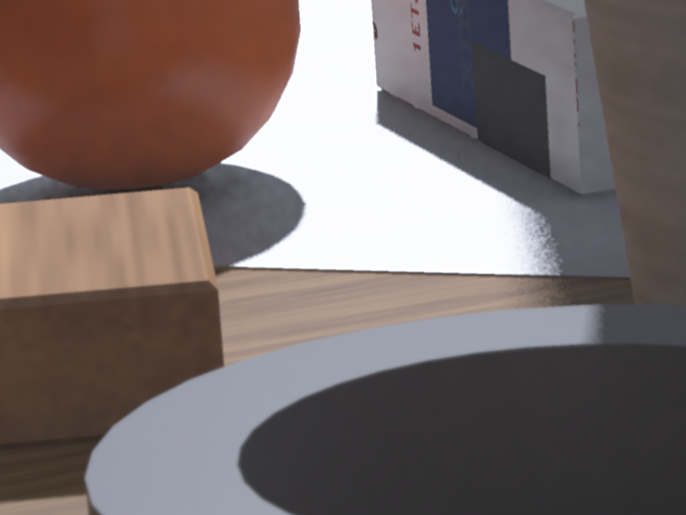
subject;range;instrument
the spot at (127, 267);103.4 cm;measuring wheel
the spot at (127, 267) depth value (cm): 103.4
